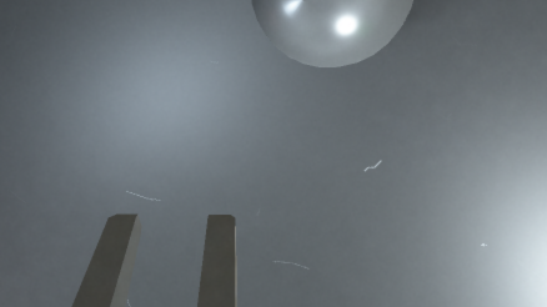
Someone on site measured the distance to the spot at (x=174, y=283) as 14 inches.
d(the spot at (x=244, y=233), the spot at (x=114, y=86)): 5.4 inches
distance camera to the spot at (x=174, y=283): 14 inches
